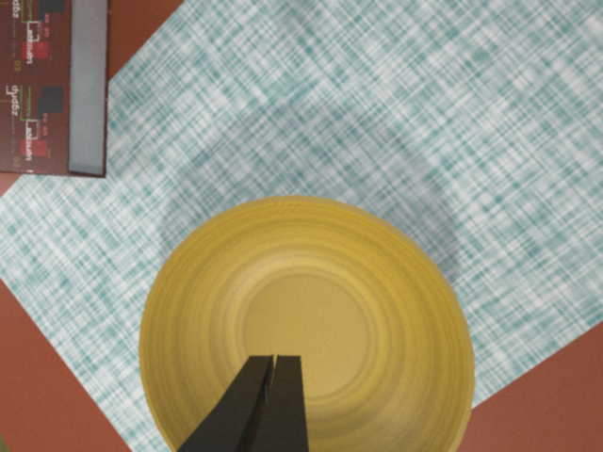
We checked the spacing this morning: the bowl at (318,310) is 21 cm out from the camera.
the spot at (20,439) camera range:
26 cm
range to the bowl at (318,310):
21 cm
